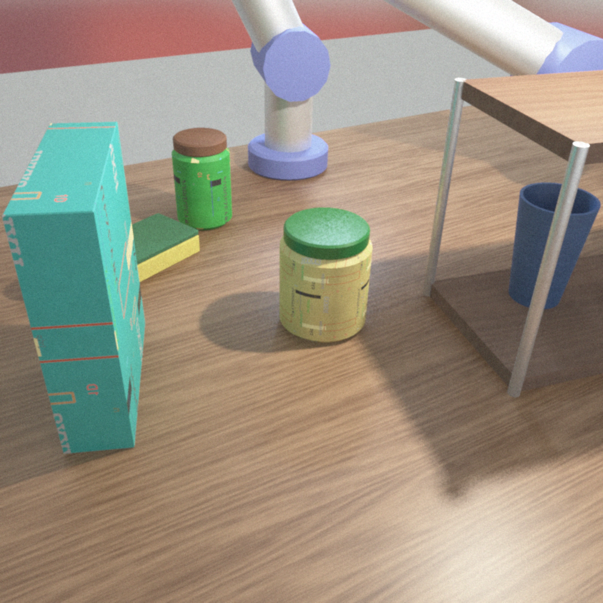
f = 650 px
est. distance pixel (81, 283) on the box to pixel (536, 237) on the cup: 413 millimeters
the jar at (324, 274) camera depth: 575 millimeters
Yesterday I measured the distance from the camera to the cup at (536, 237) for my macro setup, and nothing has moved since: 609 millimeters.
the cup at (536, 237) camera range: 609 millimeters
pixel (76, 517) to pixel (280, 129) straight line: 631 millimeters
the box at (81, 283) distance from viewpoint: 420 millimeters
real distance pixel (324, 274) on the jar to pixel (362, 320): 80 millimeters
